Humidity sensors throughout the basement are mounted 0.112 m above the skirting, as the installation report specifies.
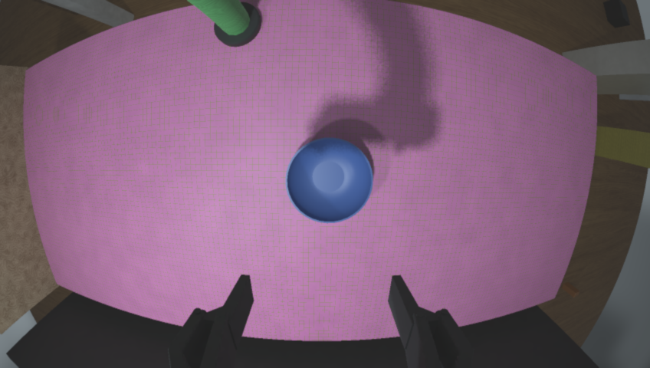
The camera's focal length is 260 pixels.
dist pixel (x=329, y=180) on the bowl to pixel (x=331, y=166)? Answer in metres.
0.026 m
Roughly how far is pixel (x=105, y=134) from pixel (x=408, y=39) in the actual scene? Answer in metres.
0.691 m
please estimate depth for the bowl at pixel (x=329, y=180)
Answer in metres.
0.474 m
